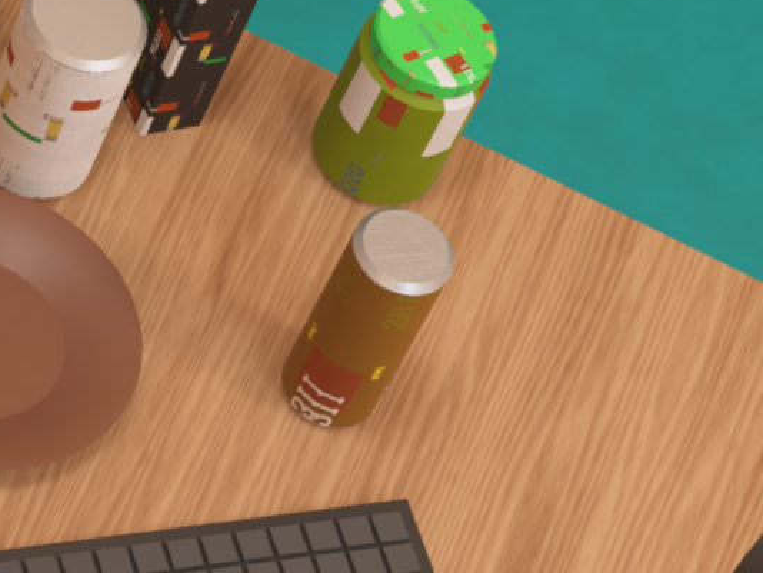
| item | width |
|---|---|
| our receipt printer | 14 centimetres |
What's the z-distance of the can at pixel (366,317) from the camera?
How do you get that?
Real size: about 5.1 cm
Edge pixels: (322, 293), (410, 343)
Apparent size = sqrt((410 - 322)^2 + (343 - 293)^2) = 101 px
Focal length: about 4200 px
Depth = focal length * real size / apparent size = 4200 * 5.1 / 101 = 212.1 cm
